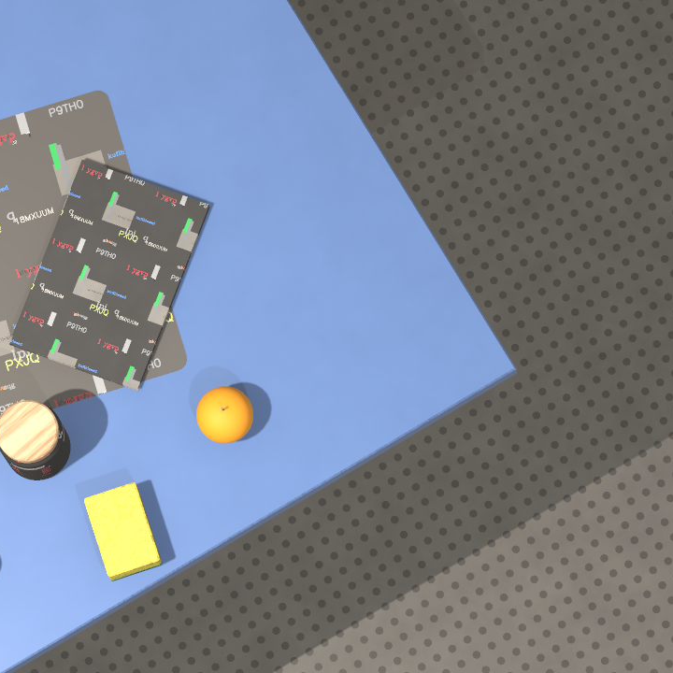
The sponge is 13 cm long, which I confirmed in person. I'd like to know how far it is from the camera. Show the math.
True size ≈ 13.0 cm, as given
Edge pixels: (109, 490), (136, 573)
Apparent size = sqrt((136 - 109)^2 + (573 - 490)^2) = 87 px
Focal length ≈ 4430 px
Distance from the camera = focal length * true size / apparent size = 4430 * 13.0 / 87 = 662.0 cm
